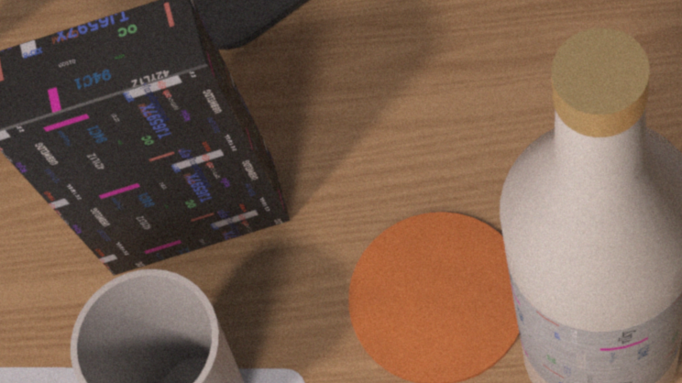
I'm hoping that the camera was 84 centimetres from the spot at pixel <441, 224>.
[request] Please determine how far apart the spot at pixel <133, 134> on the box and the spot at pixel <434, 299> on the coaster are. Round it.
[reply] roughly 19 centimetres
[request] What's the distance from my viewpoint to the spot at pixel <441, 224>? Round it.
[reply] It's 77 centimetres away.
